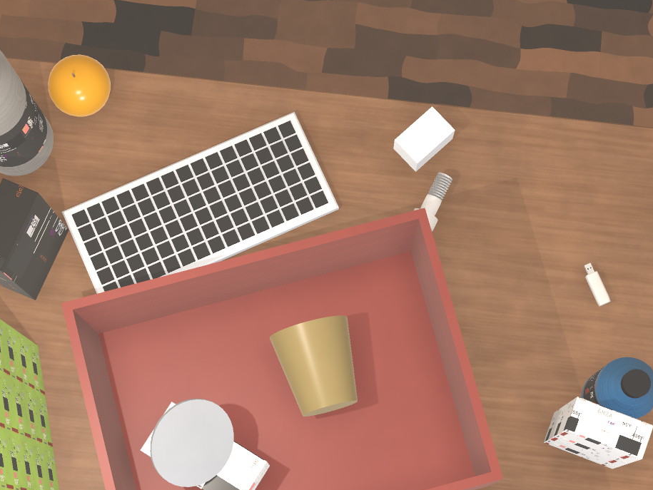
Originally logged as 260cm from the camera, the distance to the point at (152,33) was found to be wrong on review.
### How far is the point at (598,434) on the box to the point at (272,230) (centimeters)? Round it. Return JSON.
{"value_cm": 46}

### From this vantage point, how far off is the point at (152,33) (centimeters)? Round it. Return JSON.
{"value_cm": 257}

